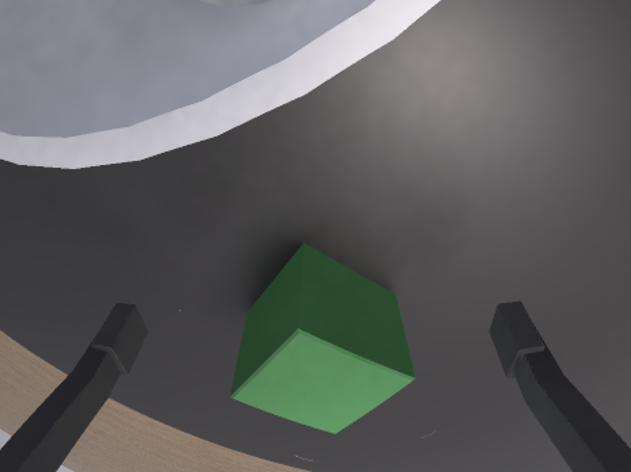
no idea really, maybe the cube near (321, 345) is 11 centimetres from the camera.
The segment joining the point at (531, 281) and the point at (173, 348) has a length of 15.9 centimetres.
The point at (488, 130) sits 10.4 centimetres from the camera.
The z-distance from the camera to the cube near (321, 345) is 9.6 centimetres.
